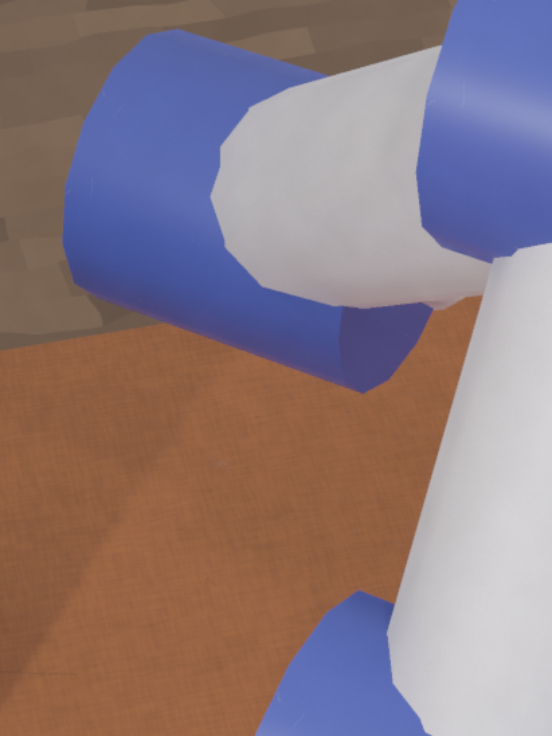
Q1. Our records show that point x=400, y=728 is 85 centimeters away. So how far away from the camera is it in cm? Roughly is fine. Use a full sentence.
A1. The distance between the lens and point x=400, y=728 is 85 centimeters.

